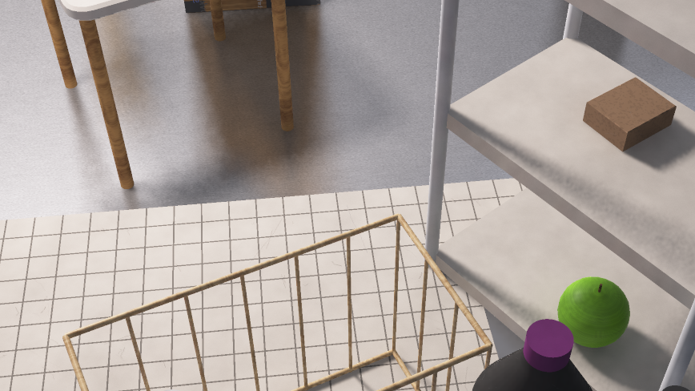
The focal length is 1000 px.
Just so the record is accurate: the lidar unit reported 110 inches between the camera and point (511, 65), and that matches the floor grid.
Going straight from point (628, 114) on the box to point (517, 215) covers 11.1 inches.
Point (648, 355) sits 43.6 inches from the camera.
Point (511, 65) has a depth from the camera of 110 inches.
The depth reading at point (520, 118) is 41.2 inches.
